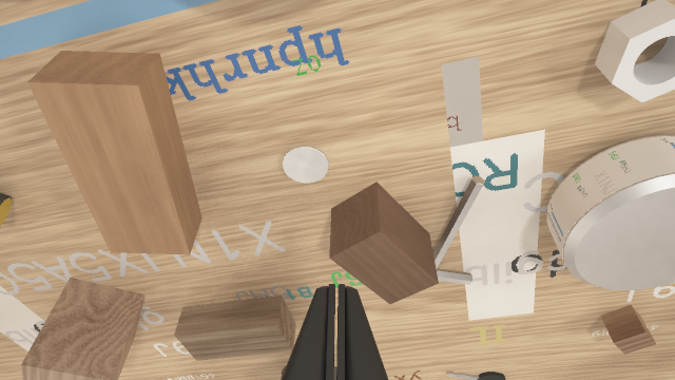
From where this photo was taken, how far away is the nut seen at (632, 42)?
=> 170 mm
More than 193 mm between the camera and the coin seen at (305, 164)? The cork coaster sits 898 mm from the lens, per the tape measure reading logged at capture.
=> Yes
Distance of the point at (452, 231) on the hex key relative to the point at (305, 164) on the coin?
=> 94 mm
